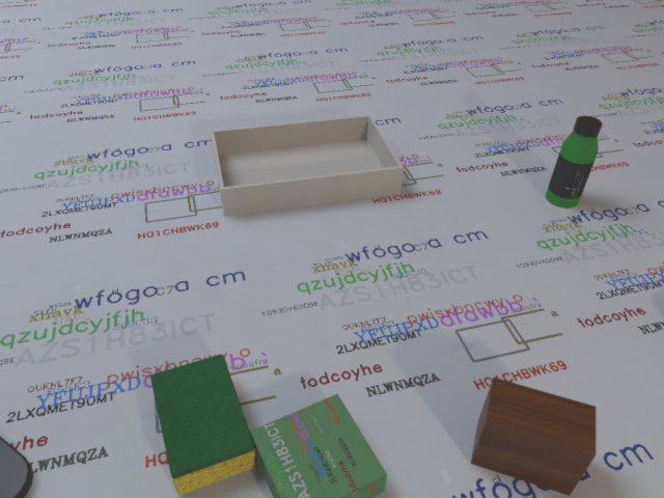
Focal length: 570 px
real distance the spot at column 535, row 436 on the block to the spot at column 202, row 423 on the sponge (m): 0.26
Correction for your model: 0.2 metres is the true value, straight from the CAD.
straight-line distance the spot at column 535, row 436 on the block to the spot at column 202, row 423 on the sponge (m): 0.2
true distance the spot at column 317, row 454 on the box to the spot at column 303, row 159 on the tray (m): 0.37
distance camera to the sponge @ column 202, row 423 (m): 0.35
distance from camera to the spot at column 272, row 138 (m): 0.64
